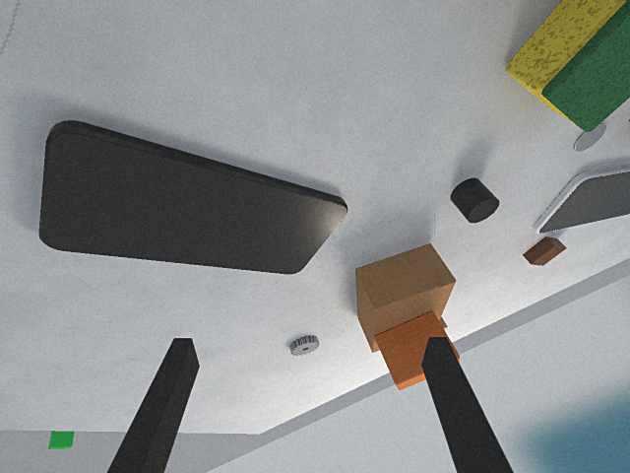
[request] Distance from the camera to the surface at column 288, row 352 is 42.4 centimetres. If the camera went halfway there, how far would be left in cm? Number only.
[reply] 21.2
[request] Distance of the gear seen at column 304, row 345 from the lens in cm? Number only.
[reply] 39.9
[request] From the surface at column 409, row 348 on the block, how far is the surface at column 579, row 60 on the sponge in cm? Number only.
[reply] 25.2
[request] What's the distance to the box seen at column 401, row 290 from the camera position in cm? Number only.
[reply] 29.8
